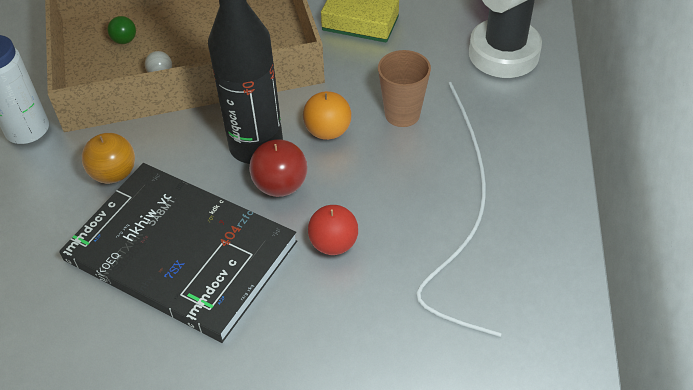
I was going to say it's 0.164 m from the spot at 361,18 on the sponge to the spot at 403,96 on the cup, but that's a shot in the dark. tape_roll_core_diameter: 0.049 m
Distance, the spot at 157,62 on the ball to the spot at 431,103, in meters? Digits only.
0.402
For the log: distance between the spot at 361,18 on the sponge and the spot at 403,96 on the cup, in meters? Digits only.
0.213
